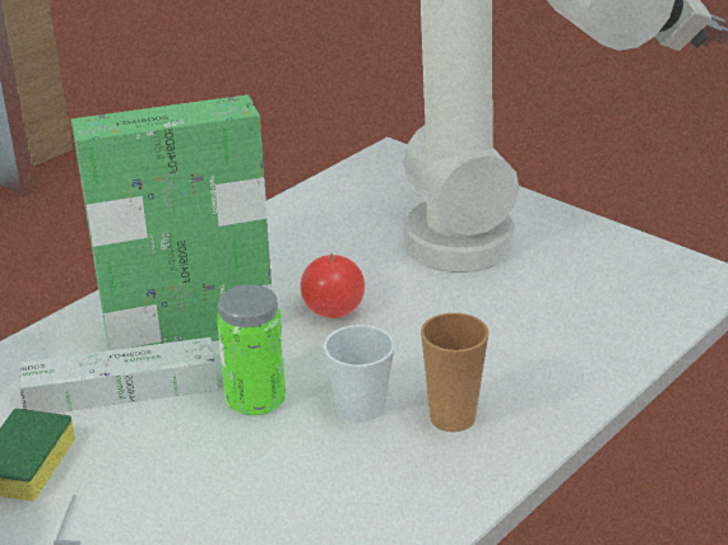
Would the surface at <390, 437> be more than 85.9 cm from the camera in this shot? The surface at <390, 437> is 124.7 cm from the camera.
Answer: yes
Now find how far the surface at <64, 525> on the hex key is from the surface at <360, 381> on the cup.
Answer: approx. 31 cm
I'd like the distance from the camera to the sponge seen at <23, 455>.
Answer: approx. 118.9 cm
